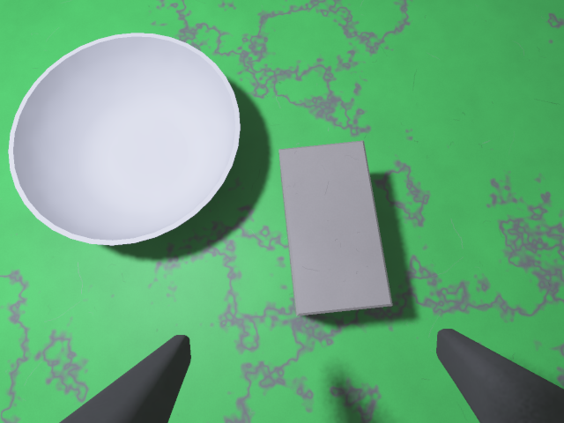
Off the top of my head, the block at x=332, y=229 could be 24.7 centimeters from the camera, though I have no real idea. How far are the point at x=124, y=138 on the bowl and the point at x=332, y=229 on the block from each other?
Between the point at x=124, y=138 on the bowl and the point at x=332, y=229 on the block, the distance is 17.9 centimeters.
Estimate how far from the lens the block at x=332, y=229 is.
The depth of the block at x=332, y=229 is 20.3 centimeters.
